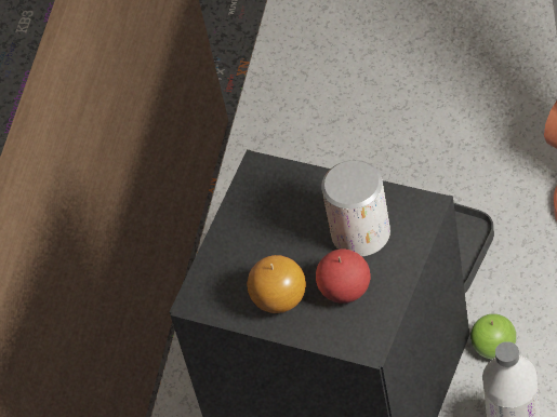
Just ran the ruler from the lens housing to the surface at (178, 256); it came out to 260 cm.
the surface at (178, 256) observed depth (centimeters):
260
